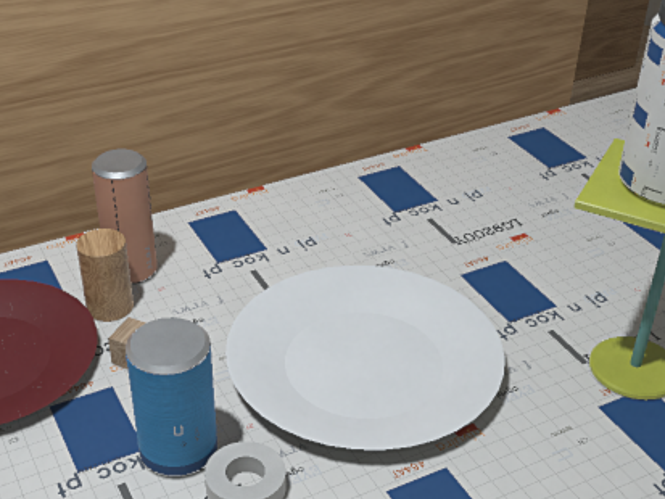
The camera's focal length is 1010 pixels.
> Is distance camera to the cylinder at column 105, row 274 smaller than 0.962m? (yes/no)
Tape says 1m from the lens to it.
no
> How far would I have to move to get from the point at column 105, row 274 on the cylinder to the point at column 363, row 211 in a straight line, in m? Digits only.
0.346
